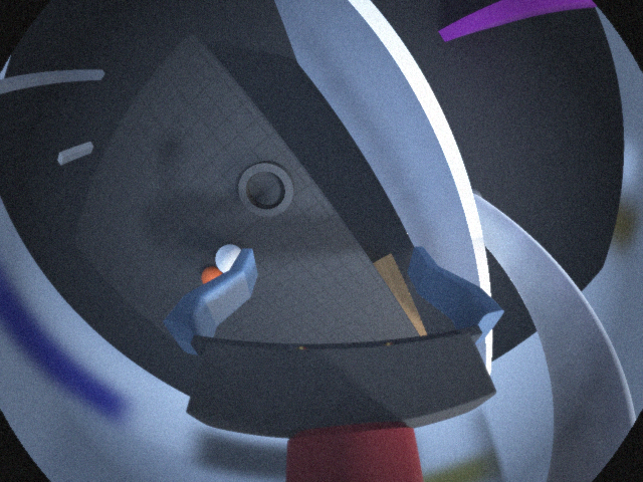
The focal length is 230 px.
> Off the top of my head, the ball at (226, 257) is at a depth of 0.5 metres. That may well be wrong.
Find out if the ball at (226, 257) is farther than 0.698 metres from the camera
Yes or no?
No
